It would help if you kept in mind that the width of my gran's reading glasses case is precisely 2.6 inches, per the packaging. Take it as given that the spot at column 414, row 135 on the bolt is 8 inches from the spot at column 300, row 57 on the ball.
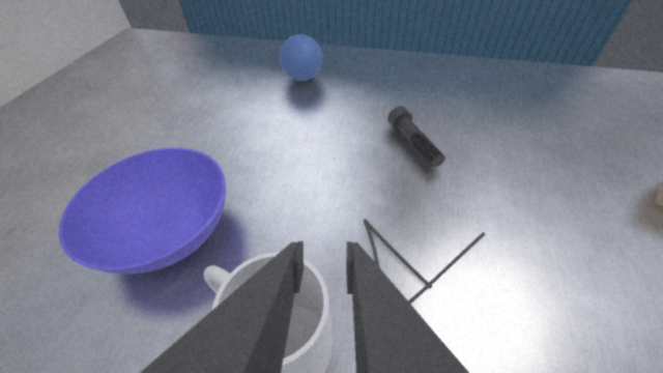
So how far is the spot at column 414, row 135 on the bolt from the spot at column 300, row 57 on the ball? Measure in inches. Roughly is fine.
8 inches
